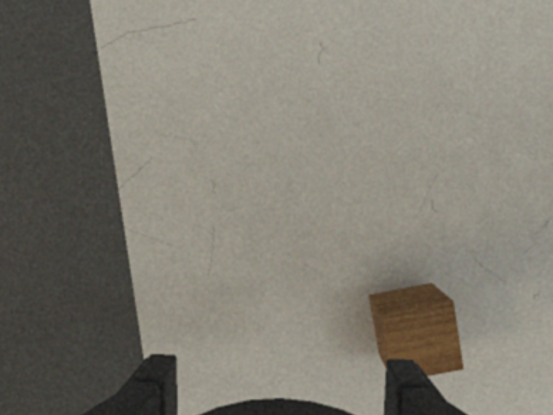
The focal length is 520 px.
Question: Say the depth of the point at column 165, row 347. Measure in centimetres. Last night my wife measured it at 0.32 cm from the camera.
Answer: Roughly 25.6 cm. The 0.32 cm figure must have the wrong number or unit.

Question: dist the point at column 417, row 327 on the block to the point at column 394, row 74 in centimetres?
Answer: 11.4 cm.

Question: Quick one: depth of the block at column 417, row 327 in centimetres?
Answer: 22.3 cm.

